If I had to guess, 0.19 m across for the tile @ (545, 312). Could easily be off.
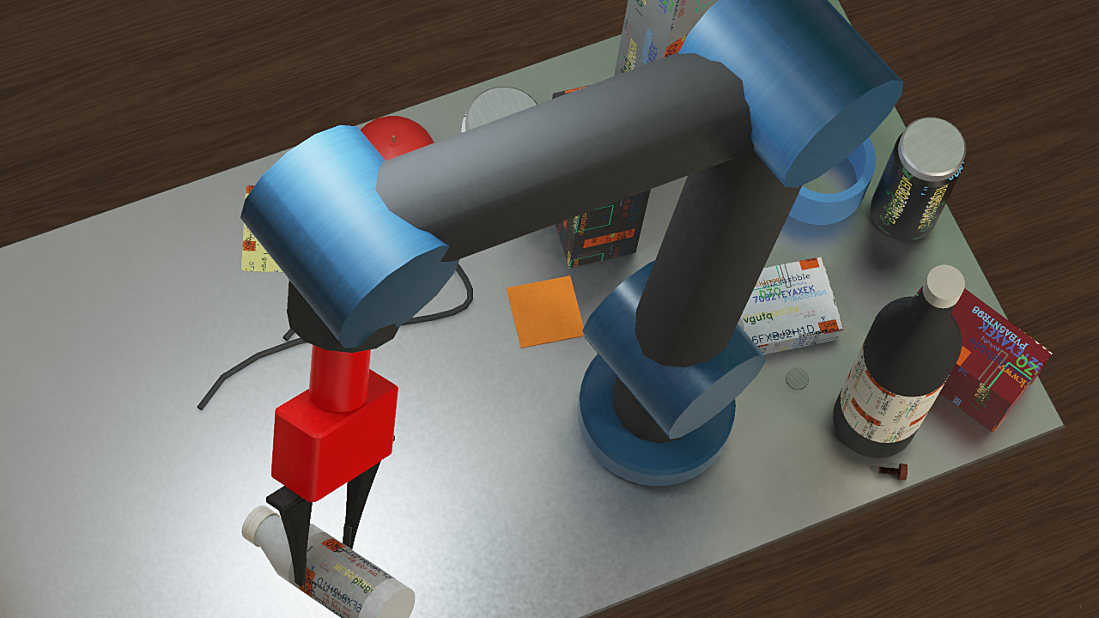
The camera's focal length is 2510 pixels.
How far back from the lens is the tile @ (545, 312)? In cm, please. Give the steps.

Real span ≈ 5.8 cm
Endpoints: (514, 318), (577, 305)
Span in pixels = √((577 - 514)² + (318 - 305)²) = 64 px
Depth = focal length · real span / span in pixels = 2510 · 5.8 / 64 = 227.5 cm
